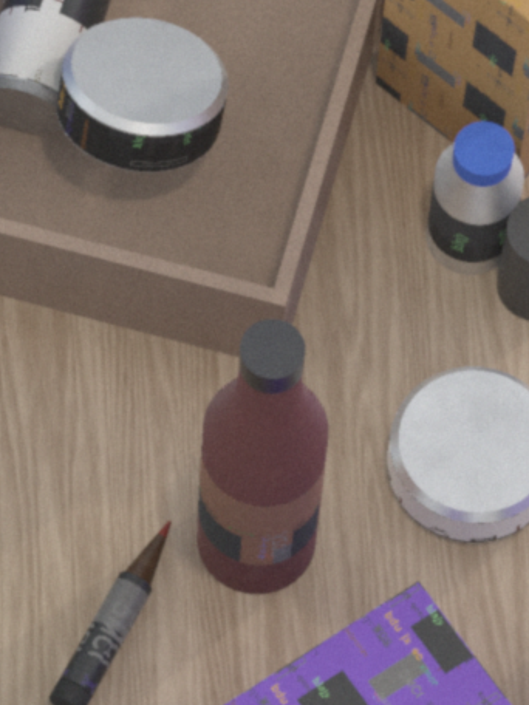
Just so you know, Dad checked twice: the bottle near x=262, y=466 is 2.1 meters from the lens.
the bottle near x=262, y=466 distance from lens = 2.1 meters
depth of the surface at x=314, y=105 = 2.3 meters
